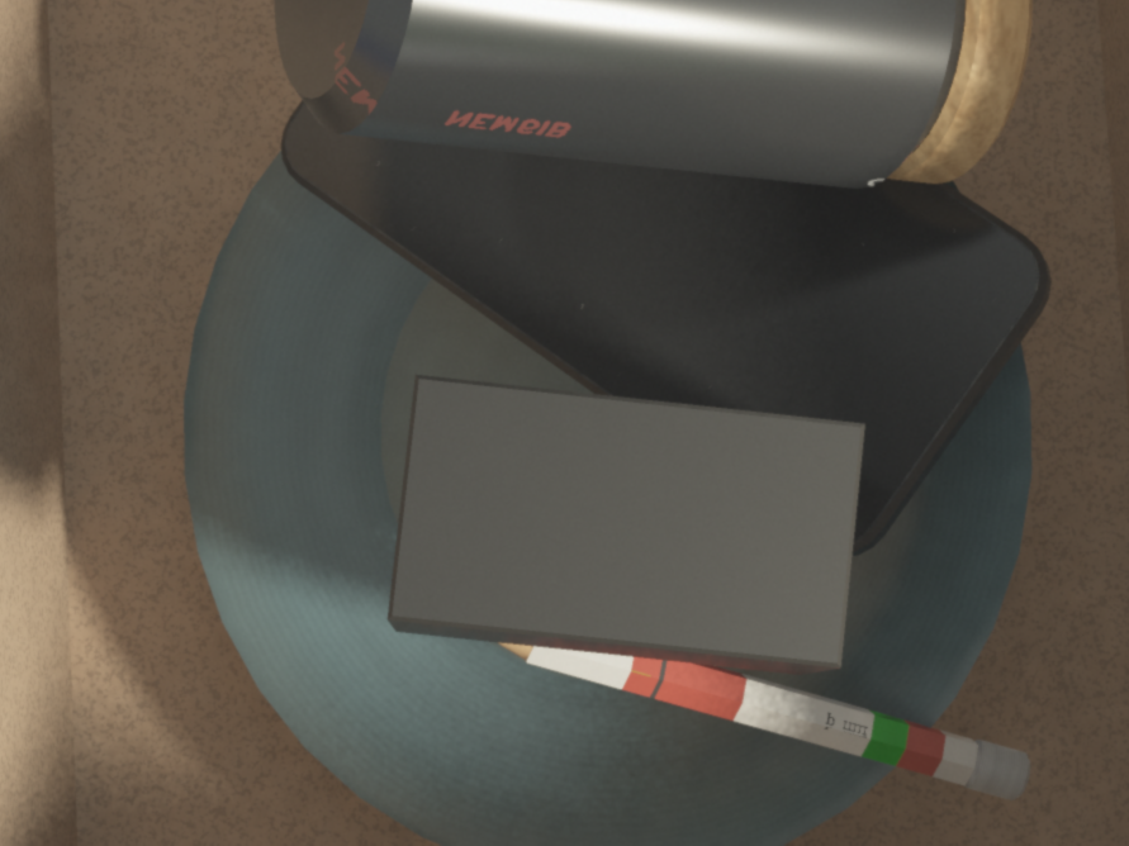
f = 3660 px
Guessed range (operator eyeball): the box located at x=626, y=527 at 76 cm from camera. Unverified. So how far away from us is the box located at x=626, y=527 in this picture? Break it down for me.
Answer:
Physical span: about 8.2 cm
Edges: (401, 502), (852, 552)
Span in the image = sqrt((852 - 401)^2 + (552 - 502)^2) = 454 px
Depth = focal length * physical span / span in the image = 3660 * 8.2 / 454 = 66.1 cm
